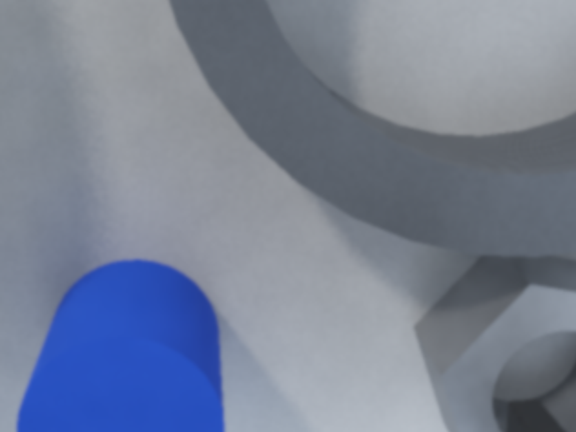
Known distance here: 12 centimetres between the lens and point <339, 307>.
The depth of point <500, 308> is 10.8 centimetres.
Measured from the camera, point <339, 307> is 12 centimetres away.
